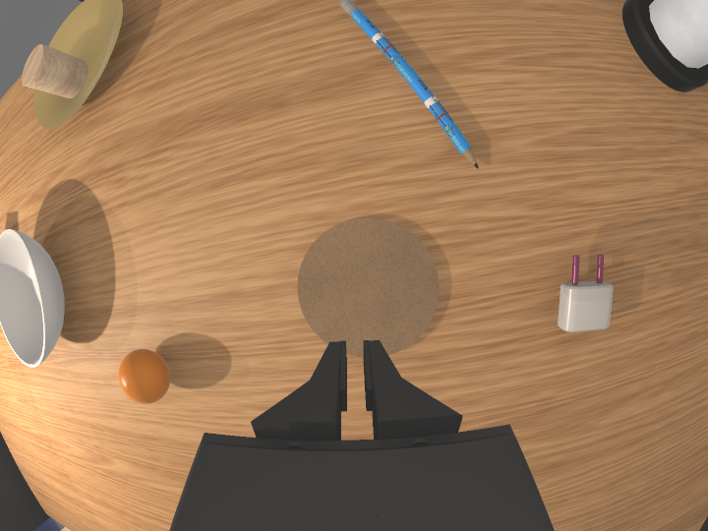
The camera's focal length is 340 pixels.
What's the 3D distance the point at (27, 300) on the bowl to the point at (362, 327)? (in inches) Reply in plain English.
About 14.8 inches apart.
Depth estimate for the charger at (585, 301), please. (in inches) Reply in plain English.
Depth: 6.5 inches.
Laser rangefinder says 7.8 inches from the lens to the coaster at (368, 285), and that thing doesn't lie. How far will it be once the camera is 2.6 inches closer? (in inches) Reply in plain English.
Going by the figure you gave, it's 5.2 inches.
